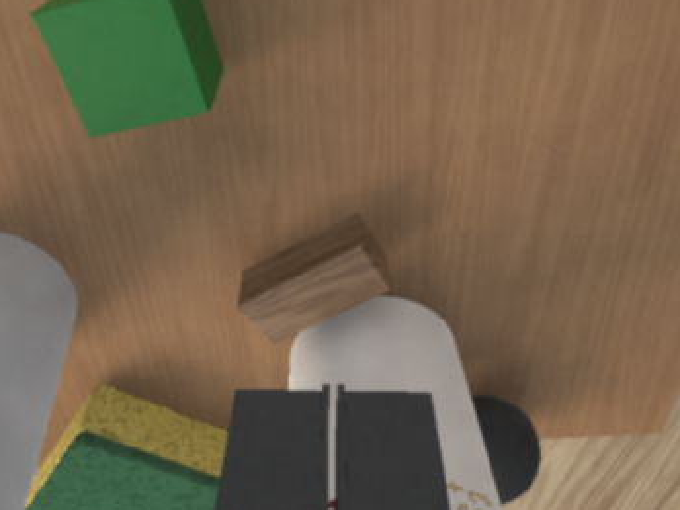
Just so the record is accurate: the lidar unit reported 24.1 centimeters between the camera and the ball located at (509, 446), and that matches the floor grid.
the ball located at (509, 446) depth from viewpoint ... 24.1 centimeters
